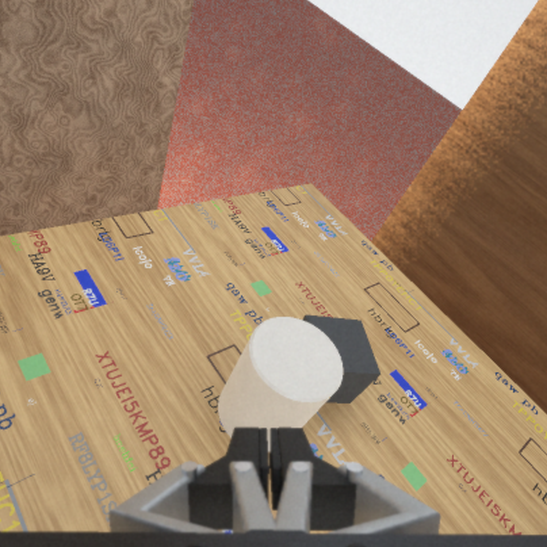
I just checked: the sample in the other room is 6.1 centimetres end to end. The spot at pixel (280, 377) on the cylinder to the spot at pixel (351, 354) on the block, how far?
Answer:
Around 7.8 centimetres.
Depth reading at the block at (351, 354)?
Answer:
I'd estimate 26.6 centimetres.
